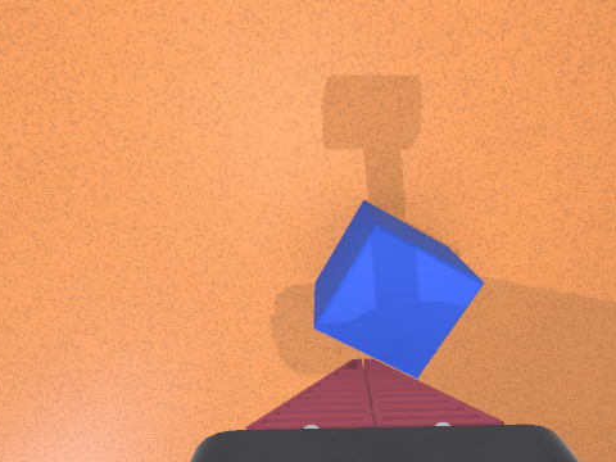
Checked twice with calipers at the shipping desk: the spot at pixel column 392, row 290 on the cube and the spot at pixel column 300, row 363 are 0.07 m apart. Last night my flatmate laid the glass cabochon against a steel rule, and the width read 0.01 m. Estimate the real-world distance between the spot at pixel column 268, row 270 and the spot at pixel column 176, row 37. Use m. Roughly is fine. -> 0.09
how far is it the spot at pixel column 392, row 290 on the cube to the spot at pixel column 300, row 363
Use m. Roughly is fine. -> 0.07
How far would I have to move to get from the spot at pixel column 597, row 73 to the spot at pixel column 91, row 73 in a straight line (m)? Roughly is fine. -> 0.18
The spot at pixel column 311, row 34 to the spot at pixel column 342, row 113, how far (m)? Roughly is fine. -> 0.03
